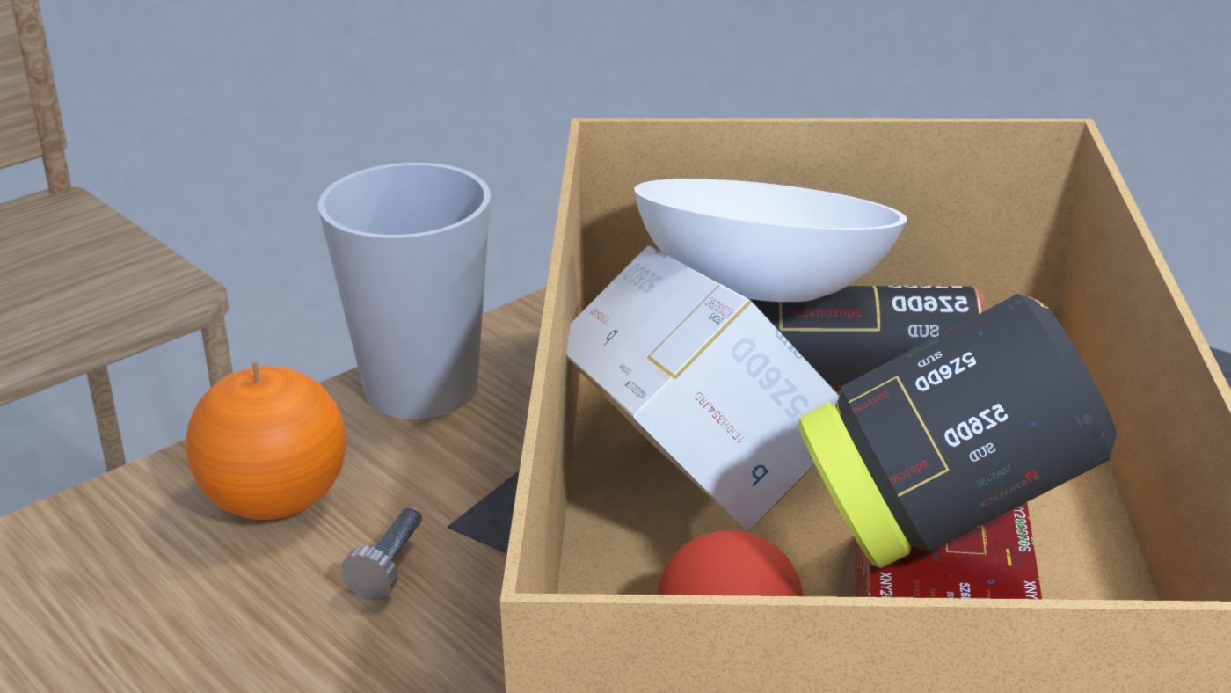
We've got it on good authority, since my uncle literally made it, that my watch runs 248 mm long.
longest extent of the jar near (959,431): 95 mm
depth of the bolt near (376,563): 711 mm
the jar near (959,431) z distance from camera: 570 mm
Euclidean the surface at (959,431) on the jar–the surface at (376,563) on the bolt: 265 mm
